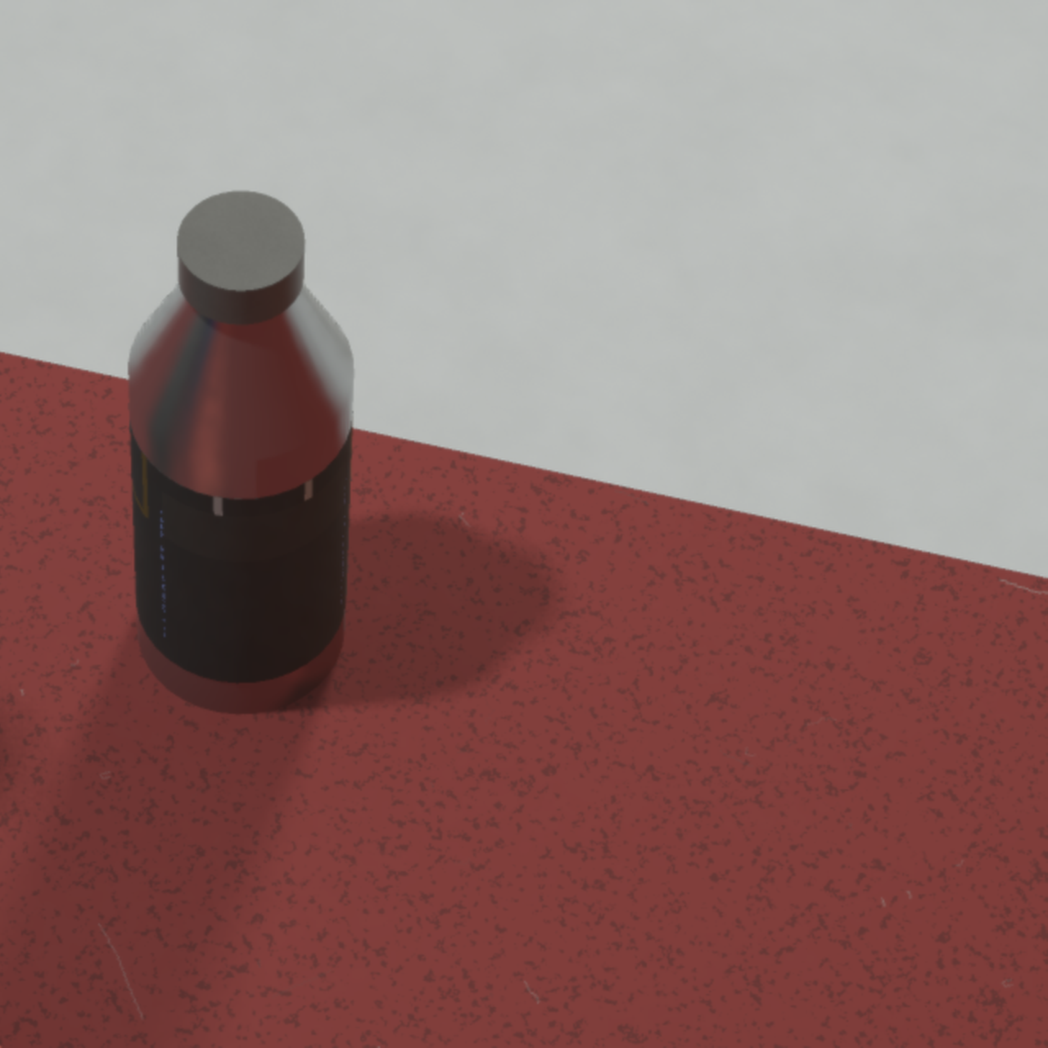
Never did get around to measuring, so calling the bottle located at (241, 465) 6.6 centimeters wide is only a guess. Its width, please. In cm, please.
Approx. 5.4 centimeters.
